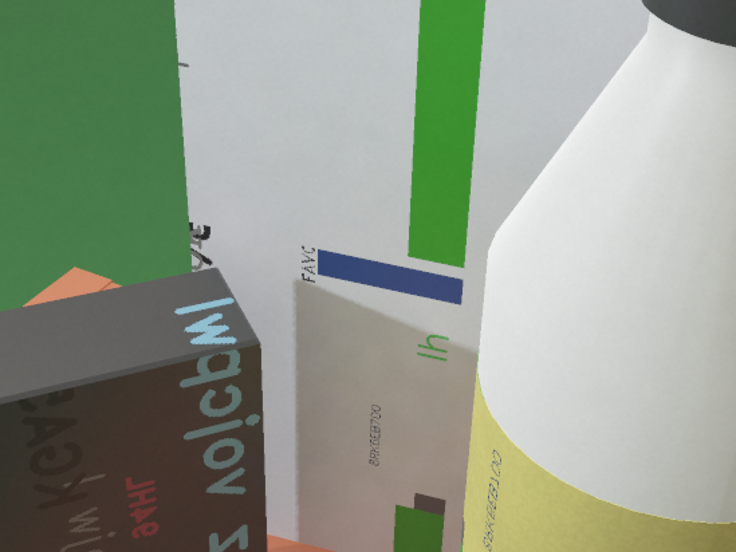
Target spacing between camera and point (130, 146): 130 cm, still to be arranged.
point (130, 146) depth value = 110.5 cm.
